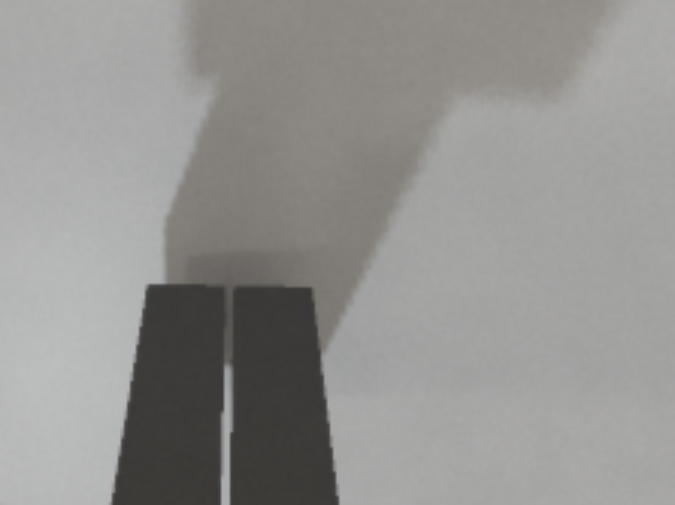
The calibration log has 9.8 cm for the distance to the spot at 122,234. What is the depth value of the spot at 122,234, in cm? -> 9.8 centimetres.
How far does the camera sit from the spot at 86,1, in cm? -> 8.7 centimetres.
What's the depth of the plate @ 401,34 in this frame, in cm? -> 9 centimetres.
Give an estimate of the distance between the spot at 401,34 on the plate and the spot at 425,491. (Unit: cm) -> 4.9 centimetres.
